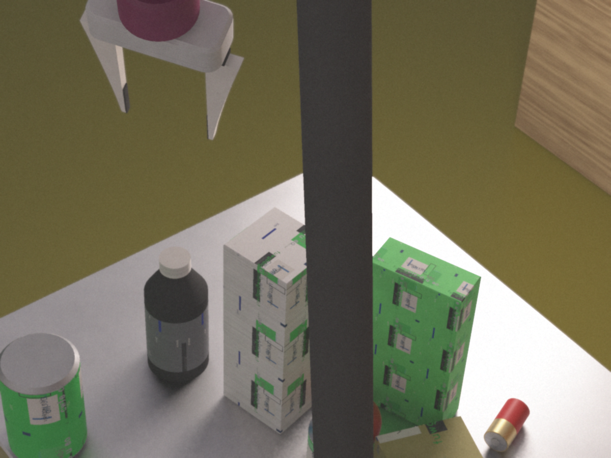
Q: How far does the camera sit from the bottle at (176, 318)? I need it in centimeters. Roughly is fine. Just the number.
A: 132
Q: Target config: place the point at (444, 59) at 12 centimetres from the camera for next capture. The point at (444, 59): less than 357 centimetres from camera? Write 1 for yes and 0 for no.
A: 1
